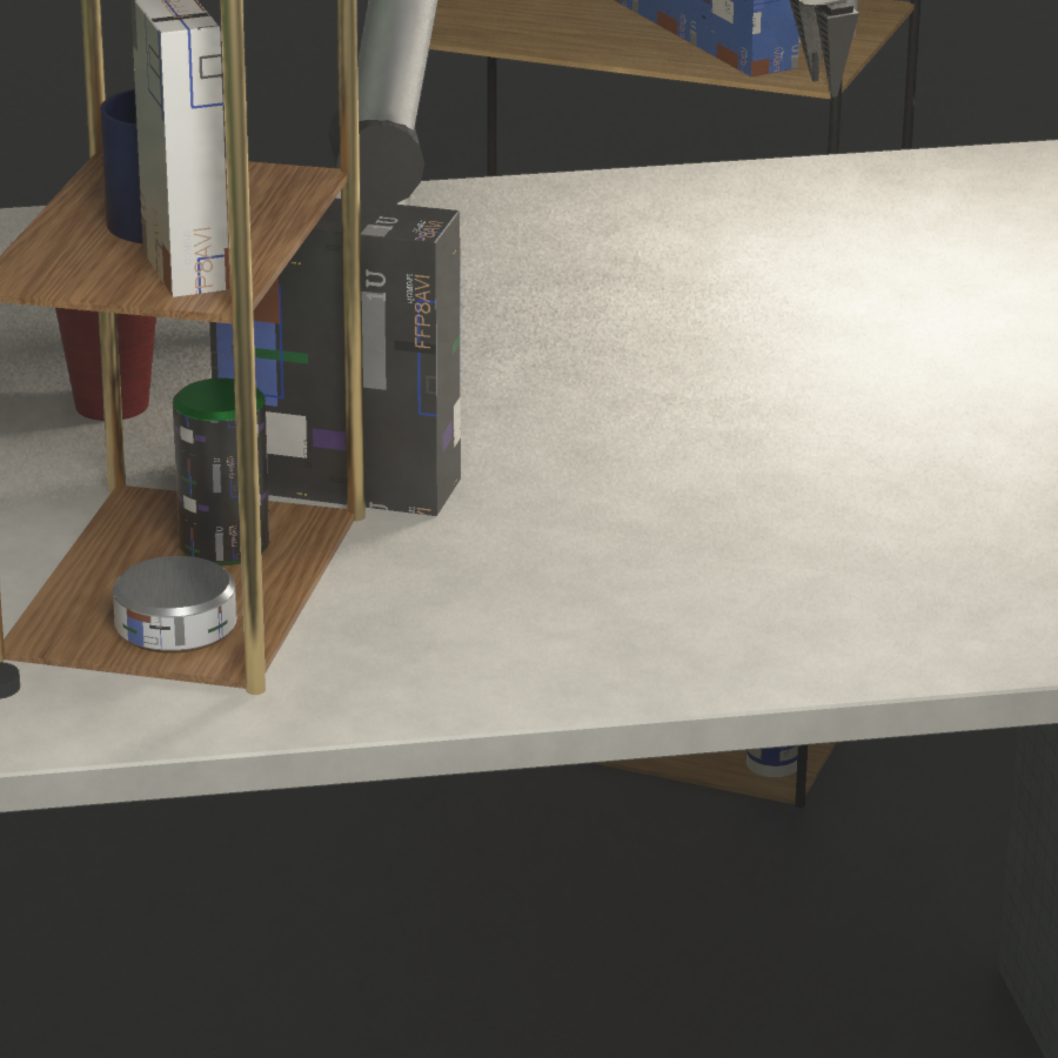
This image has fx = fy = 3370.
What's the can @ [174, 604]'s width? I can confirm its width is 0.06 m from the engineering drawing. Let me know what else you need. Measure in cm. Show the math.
Actual size ~ 6.0 cm (given)
Answer: 6.0 cm
